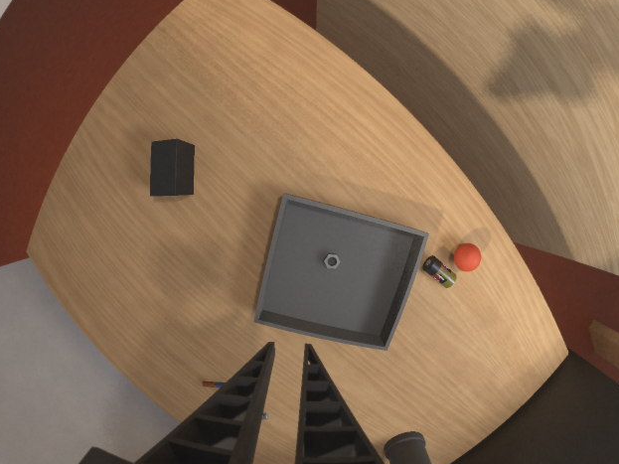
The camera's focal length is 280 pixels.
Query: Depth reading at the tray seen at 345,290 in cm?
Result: 38.5
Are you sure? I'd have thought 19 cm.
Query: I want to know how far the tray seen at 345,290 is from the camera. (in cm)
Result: 38.5
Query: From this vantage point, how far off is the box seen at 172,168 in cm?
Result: 30.9
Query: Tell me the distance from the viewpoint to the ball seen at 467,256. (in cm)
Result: 34
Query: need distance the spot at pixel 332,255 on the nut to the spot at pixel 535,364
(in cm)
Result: 53.8
